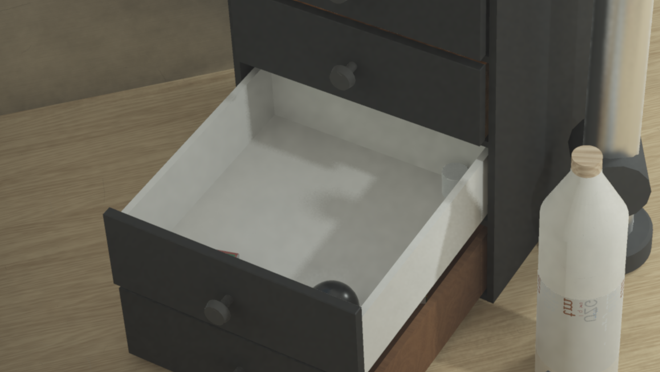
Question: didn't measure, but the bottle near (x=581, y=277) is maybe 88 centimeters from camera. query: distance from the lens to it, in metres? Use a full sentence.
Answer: Measured from the camera, the bottle near (x=581, y=277) is 2.17 m away.

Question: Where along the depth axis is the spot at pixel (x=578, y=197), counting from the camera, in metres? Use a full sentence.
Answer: The depth of the spot at pixel (x=578, y=197) is 2.13 m.

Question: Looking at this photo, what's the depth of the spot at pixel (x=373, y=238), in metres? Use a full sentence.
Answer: The z-distance from the camera to the spot at pixel (x=373, y=238) is 2.31 m.

